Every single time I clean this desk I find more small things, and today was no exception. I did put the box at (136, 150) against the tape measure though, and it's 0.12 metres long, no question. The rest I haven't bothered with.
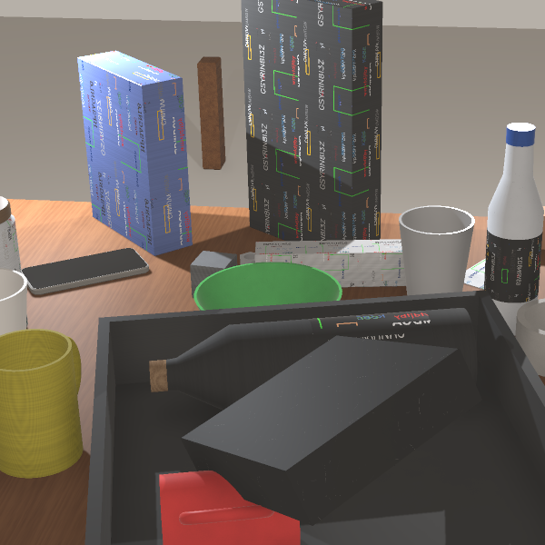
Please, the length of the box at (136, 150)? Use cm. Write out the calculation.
Actual size = 12.0 cm (from the question)
No estimate is needed, so the answer is 12.0 cm.
